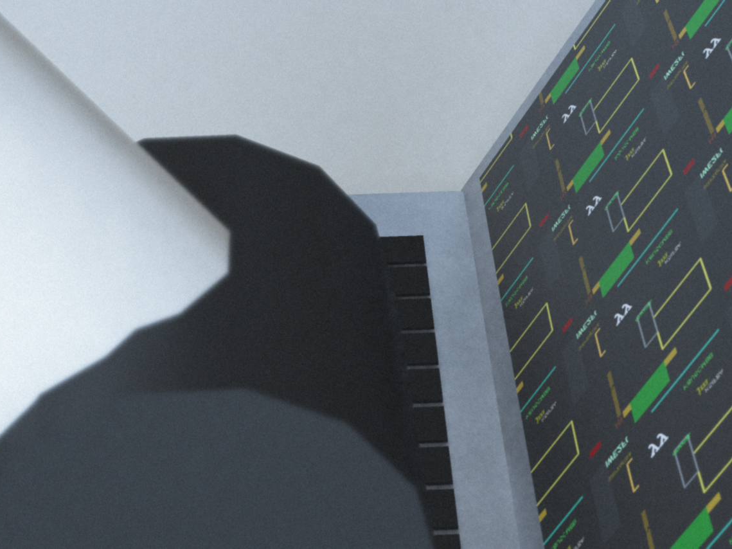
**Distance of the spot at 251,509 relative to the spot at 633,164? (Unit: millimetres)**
336 mm

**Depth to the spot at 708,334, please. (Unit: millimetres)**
476 mm

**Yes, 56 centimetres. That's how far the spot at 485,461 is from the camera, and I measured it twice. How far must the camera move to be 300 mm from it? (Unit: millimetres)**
260 mm

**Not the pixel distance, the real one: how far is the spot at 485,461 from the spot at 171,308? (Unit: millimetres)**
320 mm

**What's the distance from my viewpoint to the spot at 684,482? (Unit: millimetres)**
465 mm

